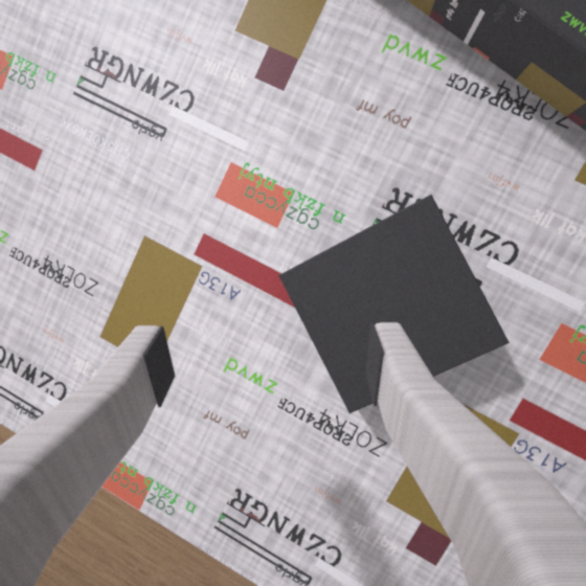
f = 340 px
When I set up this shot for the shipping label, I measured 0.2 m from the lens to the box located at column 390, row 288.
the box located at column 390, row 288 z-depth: 0.2 m.
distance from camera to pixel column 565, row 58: 0.179 m.
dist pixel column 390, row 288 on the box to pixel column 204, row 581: 1.764 m.
